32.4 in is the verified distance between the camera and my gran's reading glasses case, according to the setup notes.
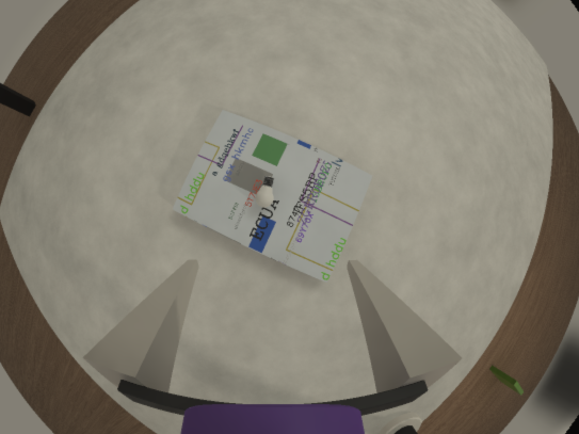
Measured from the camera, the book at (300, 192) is 10.6 in away.
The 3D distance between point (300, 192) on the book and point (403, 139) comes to 7.3 in.
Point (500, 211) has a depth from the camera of 12.2 in.
